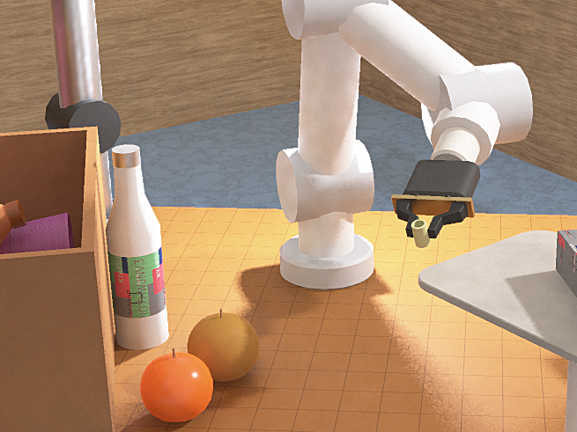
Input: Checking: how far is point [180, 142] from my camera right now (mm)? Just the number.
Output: 4914
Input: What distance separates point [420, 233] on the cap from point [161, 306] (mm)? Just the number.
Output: 339
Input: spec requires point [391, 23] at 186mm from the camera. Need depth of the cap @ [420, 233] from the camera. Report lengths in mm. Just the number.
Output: 1286
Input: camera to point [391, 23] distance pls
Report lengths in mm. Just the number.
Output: 1422
